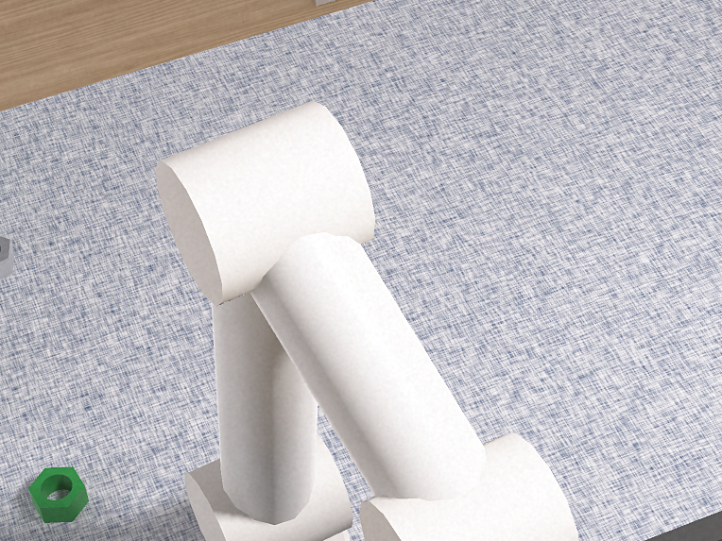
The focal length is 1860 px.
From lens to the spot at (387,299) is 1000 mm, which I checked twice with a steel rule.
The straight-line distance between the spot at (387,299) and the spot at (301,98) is 774 mm.
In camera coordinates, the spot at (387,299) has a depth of 1000 mm.
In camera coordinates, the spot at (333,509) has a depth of 1291 mm.
